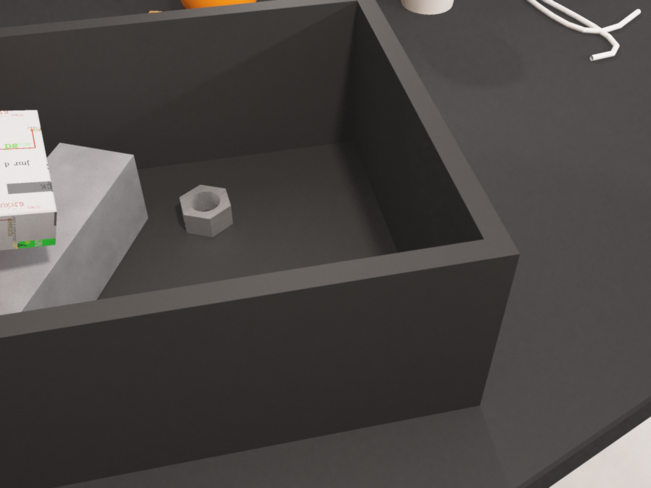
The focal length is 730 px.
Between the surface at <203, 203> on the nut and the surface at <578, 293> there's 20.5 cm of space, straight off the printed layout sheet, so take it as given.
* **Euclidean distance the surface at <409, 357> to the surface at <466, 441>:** 5.4 cm
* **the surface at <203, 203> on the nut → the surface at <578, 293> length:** 20.5 cm
